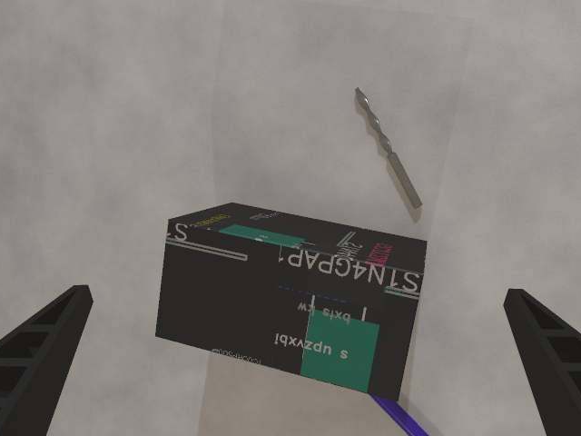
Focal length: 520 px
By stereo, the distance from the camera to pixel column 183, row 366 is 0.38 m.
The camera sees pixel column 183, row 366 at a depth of 0.38 m.
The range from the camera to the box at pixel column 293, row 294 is 0.255 m.
